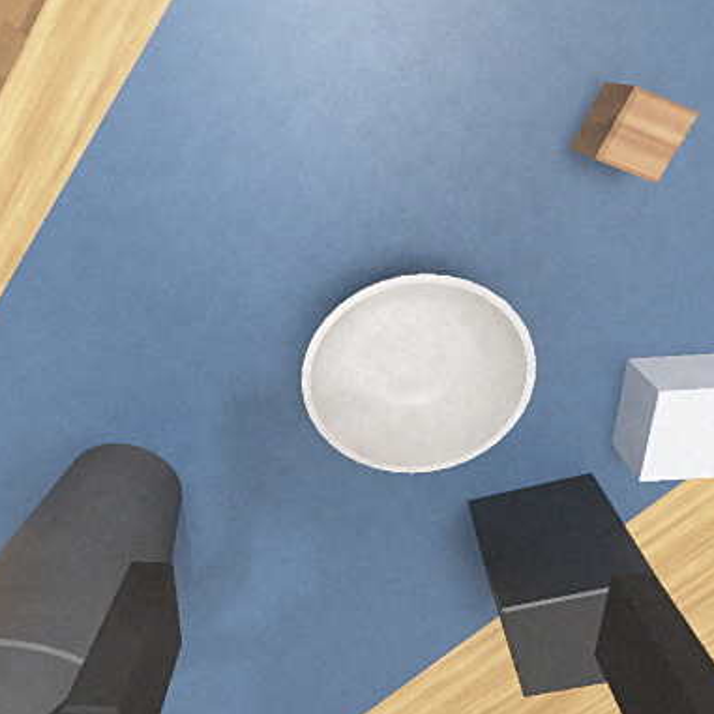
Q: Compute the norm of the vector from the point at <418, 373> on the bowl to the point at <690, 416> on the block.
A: 11 centimetres.
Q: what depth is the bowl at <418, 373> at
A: 24 centimetres.
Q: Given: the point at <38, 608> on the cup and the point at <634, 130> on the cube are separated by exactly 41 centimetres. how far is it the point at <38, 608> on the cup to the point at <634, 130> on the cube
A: 41 centimetres.
